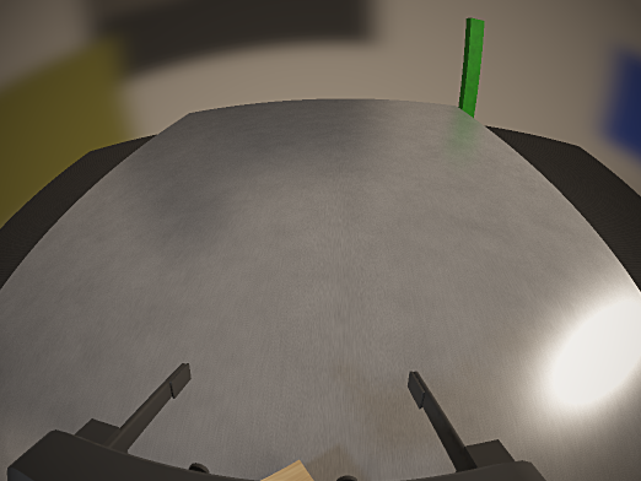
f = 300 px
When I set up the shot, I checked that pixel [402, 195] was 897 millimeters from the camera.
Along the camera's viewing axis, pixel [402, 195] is 897 millimeters out.
